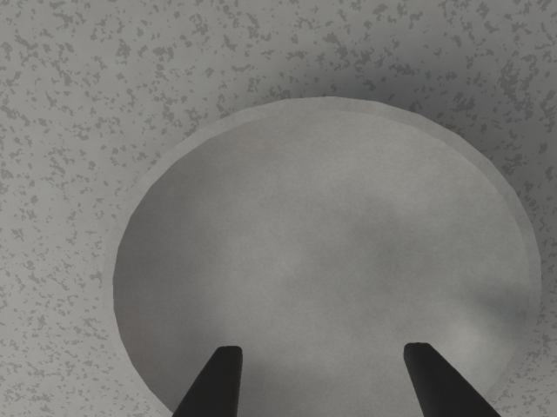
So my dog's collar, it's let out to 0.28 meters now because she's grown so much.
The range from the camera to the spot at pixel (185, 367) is 0.14 meters.
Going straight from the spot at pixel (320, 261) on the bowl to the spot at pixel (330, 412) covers 0.05 meters.
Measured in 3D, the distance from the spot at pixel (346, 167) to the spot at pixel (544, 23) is 0.06 meters.
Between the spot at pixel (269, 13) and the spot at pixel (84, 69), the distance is 0.05 meters.
